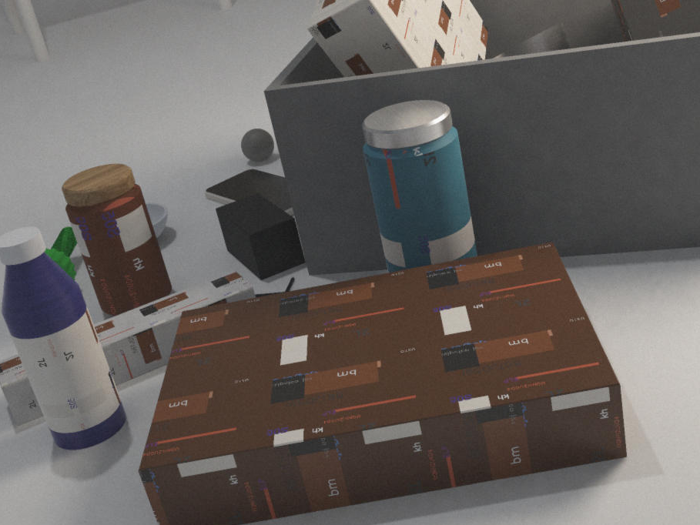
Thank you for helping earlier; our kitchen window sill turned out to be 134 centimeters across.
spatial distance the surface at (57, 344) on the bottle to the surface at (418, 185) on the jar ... 27 centimeters.
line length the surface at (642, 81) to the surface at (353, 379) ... 32 centimeters.
